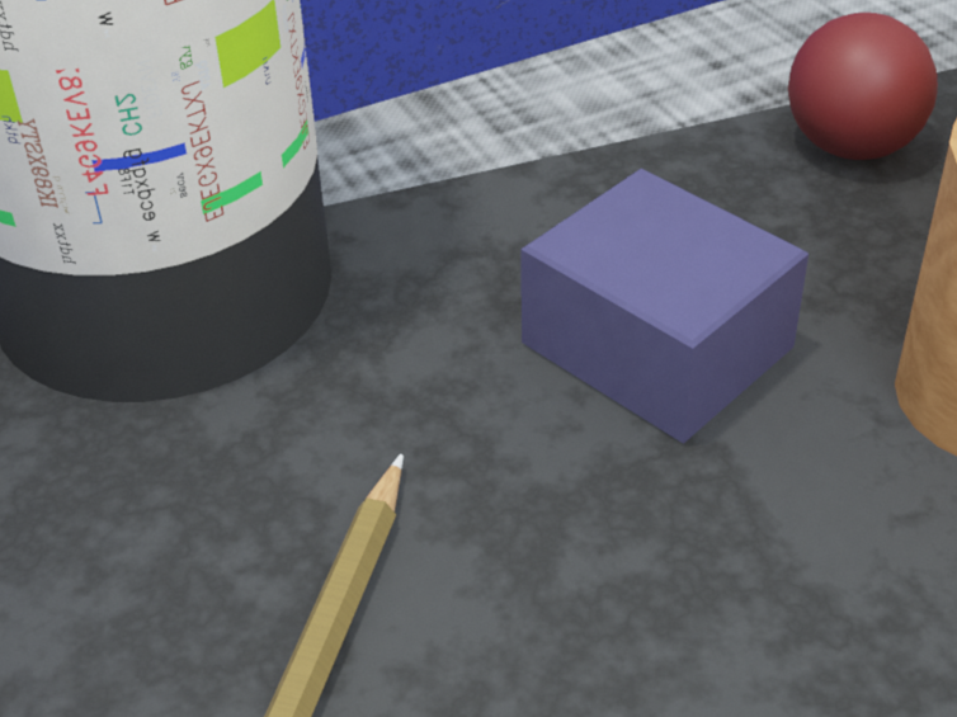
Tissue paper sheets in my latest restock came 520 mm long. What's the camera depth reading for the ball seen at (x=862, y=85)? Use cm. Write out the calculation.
Actual size ≈ 4.1 cm
Opposite edges: (788, 86), (937, 86)
Apparent size = 937 − 788 = 149 px
Focal length ≈ 1390 px
Distance = focal length × actual size ÷ apparent size = 1390 × 4.1 ÷ 149 = 38.2 cm
